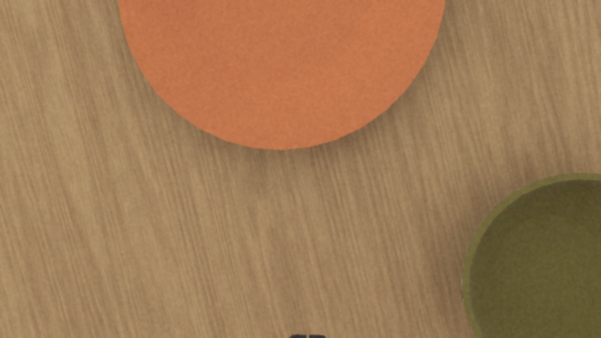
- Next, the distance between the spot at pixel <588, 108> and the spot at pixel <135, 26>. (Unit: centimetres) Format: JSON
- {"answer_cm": 23.1}
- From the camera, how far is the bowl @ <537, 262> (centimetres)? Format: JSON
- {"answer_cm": 25}
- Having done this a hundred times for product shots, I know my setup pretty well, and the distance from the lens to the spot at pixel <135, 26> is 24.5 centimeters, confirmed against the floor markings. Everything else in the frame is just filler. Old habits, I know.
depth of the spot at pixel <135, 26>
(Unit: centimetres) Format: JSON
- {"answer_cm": 24.5}
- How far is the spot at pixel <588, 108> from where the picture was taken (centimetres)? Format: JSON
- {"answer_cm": 24.7}
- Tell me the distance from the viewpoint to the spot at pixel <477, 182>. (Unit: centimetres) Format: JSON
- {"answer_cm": 25.3}
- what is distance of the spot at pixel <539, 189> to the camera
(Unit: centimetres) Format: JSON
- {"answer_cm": 23.1}
